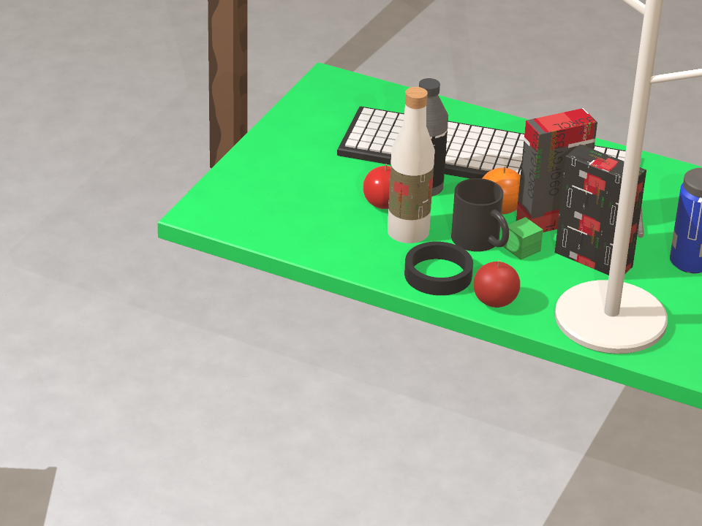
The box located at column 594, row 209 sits 2.7 m from the camera.
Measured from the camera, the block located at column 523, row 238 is 2.8 m away.
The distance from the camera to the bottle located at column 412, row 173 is 2.8 m.
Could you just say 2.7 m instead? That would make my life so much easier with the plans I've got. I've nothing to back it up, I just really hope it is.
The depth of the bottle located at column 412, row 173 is 2.8 m.
